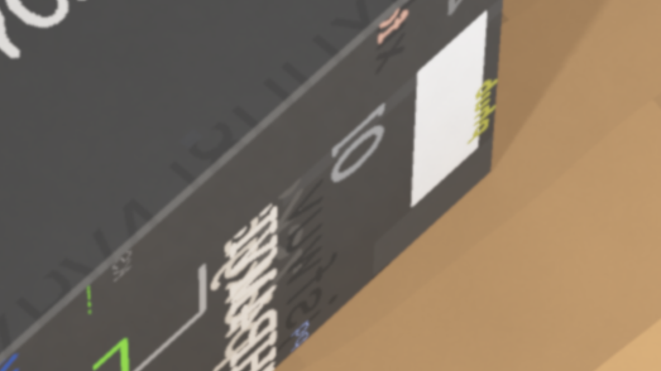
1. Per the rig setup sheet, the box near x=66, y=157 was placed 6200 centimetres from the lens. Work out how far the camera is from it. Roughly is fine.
Roughly 84 centimetres. The 6200 centimetres figure must have the wrong number or unit.
